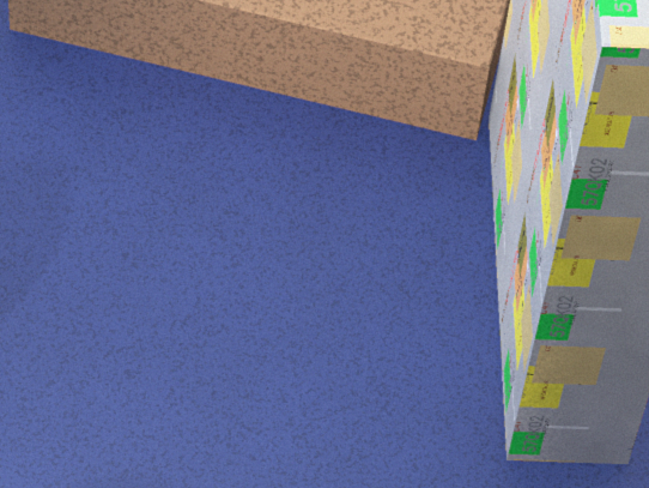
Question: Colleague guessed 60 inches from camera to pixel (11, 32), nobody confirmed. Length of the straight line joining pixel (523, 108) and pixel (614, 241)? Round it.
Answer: Looks like 5 inches.

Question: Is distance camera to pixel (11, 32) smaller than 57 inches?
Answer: yes

